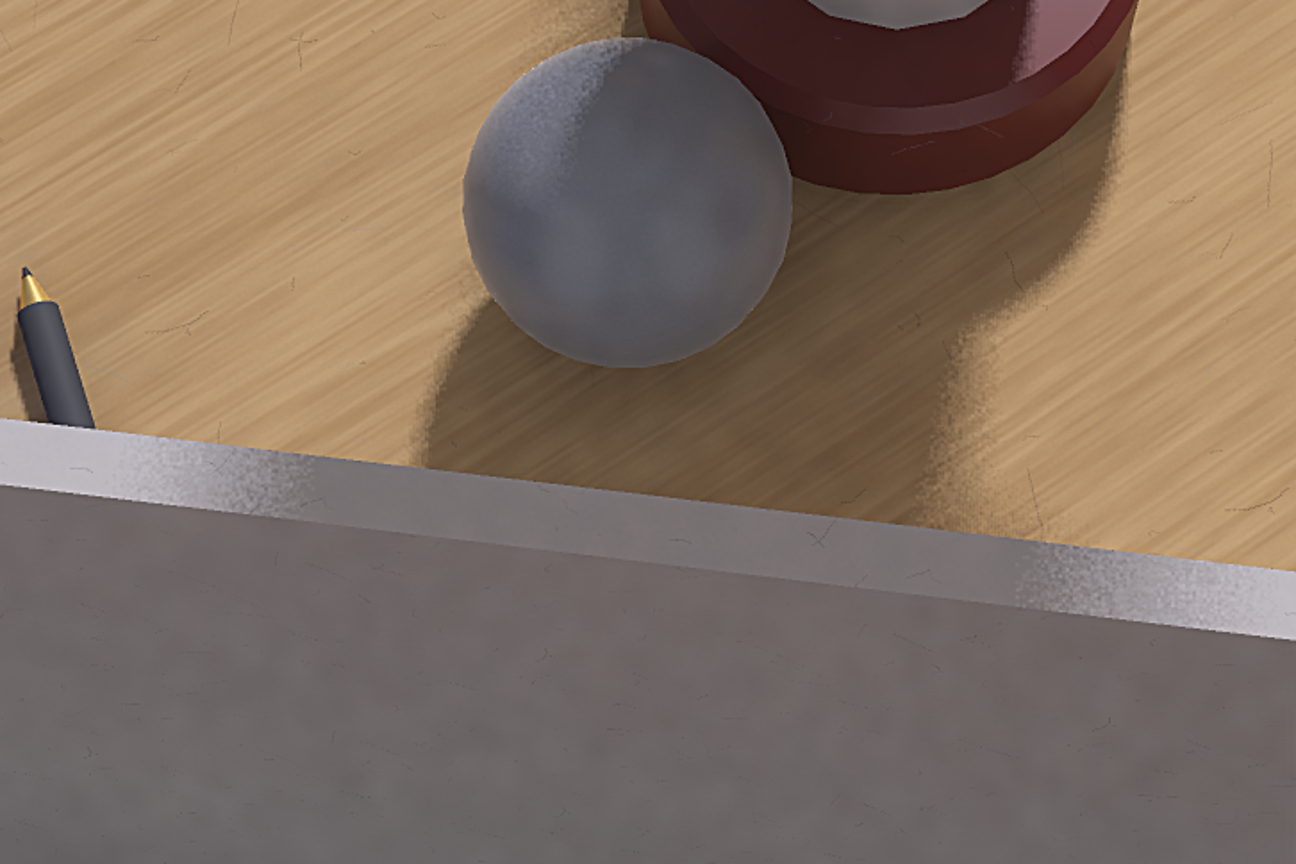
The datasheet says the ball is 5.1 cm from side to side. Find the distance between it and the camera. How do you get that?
True size = 5.1 cm (given)
Endpoints: (463, 202), (791, 202)
Size in the image = 791 - 463 = 328 px
Focal length ≈ 3230 px
Distance = focal length × true size / size in the image = 3230 × 5.1 / 328 = 50.2 cm
